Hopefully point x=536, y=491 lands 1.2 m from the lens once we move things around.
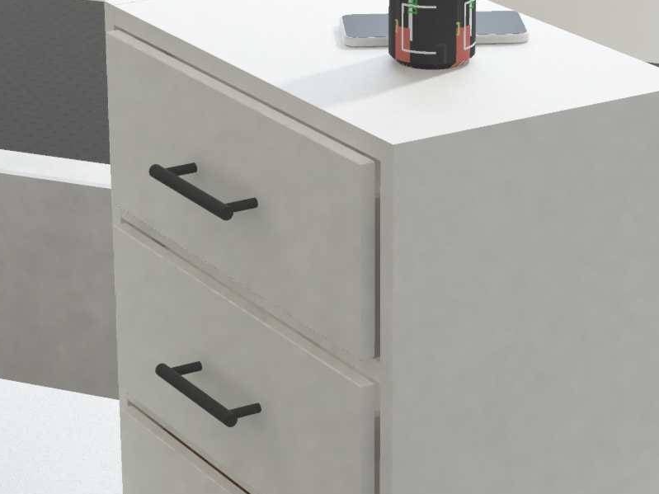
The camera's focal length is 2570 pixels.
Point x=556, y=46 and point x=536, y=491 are 0.3 m apart.
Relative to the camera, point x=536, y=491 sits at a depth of 1.9 m.
